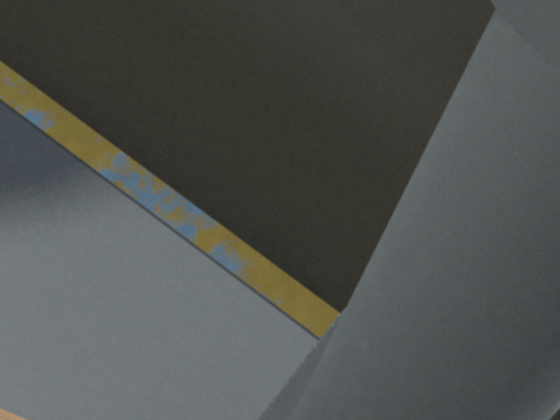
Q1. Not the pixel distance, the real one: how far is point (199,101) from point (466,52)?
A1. 41.2 centimetres

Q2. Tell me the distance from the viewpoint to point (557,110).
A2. 39.6 centimetres

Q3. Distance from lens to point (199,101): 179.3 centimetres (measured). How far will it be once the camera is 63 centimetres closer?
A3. 116.3 centimetres

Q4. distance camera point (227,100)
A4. 175.2 centimetres

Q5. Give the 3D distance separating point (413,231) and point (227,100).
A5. 125.8 centimetres

